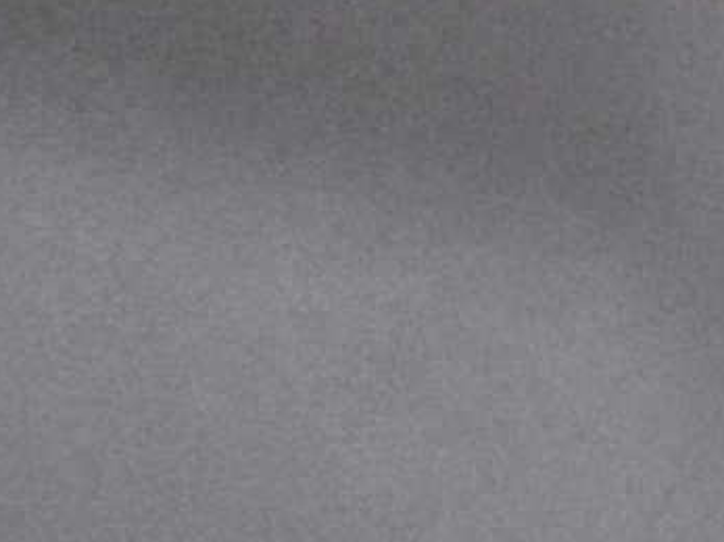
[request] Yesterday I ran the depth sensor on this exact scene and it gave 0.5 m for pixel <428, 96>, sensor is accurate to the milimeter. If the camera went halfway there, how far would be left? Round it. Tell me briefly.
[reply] That would be 0.25 m.
